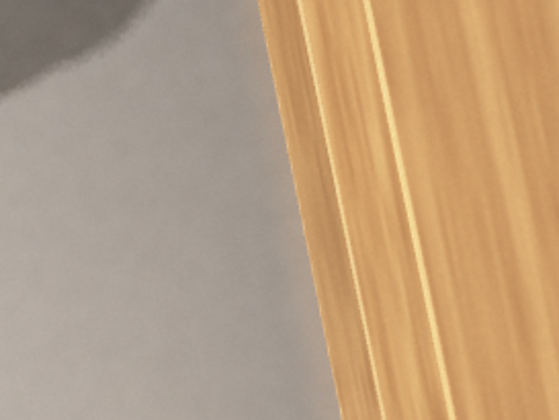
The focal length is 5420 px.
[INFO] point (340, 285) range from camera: 1.25 metres
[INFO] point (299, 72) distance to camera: 1.26 metres
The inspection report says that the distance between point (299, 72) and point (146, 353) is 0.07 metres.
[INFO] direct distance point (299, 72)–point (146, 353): 0.07 metres
